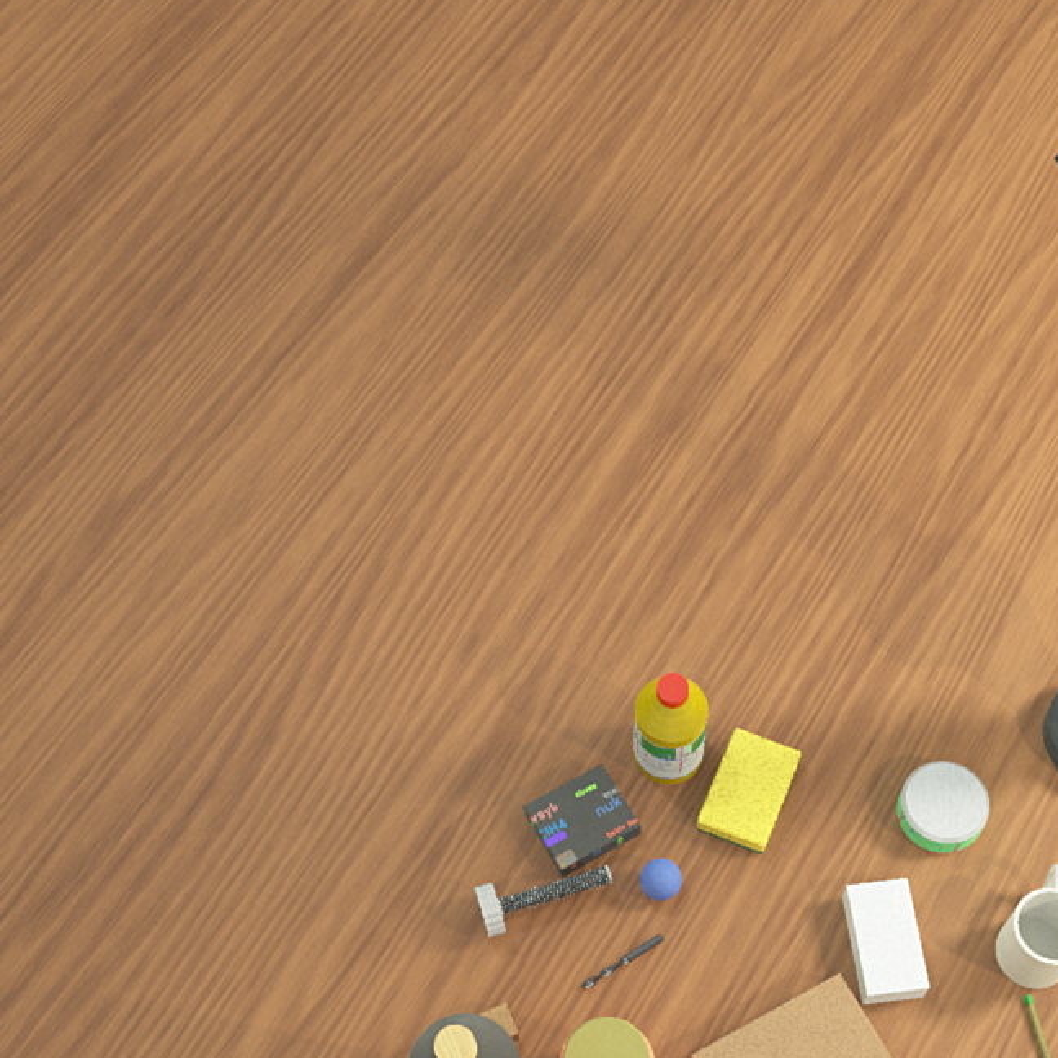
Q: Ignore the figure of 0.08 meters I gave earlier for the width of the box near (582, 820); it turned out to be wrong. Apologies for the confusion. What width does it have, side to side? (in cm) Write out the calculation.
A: Distance from the camera ~ 162.5 cm
Opposite edges: (543, 841), (623, 797)
Size in the image = sqrt((623 - 543)**2 + (841 - 797)**2) = 91 px
Focal length ~ 1690 px
Actual size = distance from the camera * size in the image / focal length = 162.5 * 91 / 1690 = 8.8 cm
